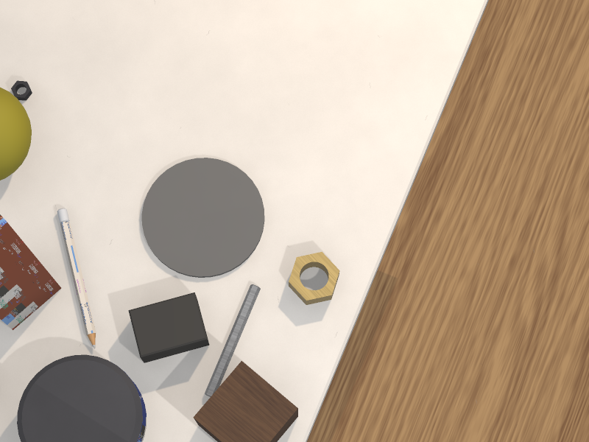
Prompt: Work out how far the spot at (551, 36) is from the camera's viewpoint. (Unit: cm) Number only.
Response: 180.3

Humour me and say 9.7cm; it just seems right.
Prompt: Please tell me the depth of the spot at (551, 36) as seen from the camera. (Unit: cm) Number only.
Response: 180.3

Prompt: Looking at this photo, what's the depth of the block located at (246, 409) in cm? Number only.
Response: 90

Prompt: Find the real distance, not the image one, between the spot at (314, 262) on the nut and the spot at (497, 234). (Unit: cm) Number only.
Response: 81.1

